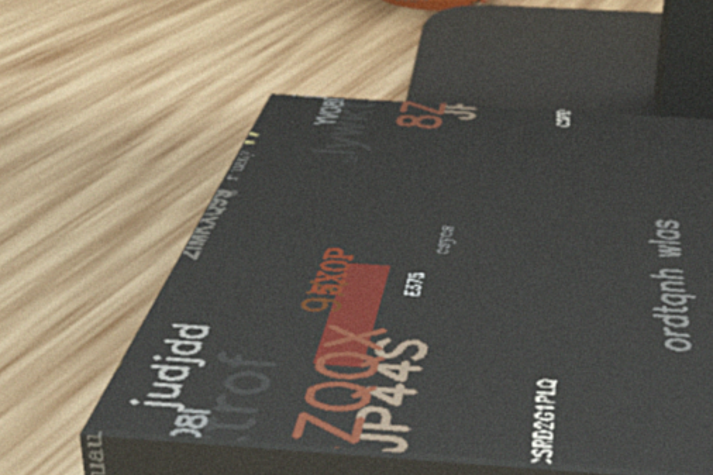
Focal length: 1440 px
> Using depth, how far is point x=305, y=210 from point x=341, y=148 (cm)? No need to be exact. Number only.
4
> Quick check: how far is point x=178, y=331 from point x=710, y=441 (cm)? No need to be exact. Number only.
10
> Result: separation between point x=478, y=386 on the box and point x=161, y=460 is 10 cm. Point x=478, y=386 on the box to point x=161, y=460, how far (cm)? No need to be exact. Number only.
10
